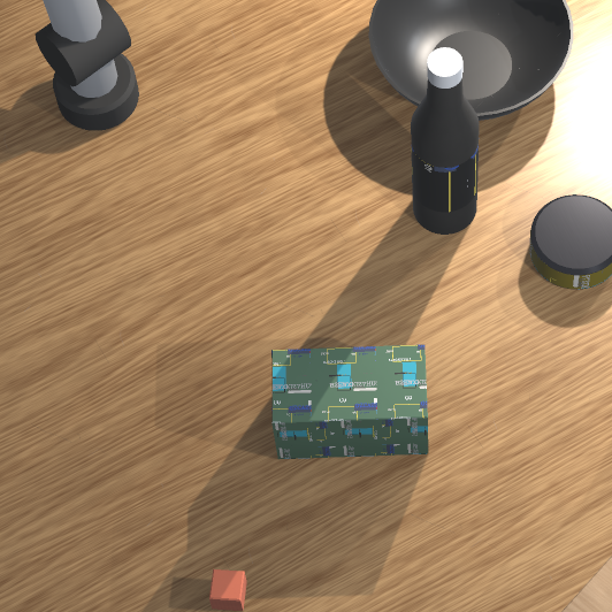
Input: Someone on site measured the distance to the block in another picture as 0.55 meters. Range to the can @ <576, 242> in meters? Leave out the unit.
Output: 1.88
